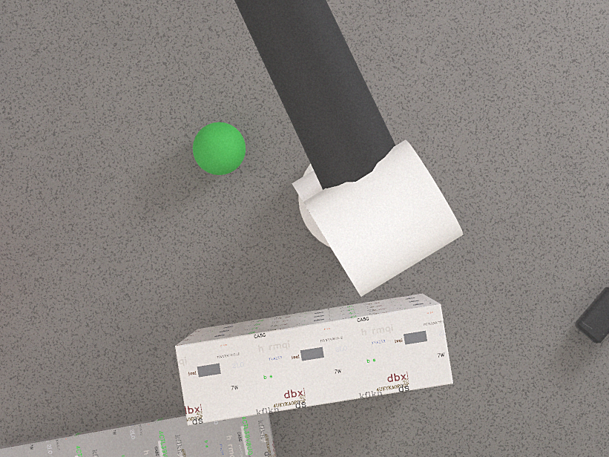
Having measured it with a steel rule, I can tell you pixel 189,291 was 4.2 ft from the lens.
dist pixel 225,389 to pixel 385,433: 0.7 ft
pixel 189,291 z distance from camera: 4.2 ft
